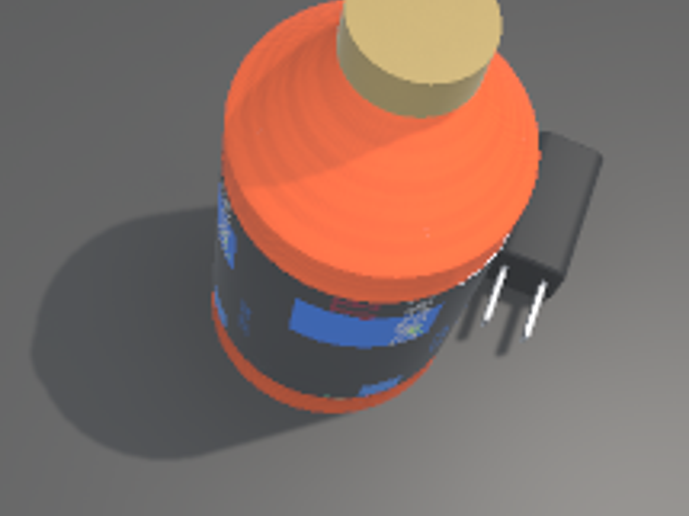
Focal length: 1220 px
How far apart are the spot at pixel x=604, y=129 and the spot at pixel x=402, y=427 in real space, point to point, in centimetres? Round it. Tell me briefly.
Just about 12 cm.
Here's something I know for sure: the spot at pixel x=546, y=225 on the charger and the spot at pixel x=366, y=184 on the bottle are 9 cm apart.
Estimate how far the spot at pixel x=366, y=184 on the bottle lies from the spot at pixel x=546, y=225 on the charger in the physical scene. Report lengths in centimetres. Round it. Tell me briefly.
According to the information above, 9 cm.
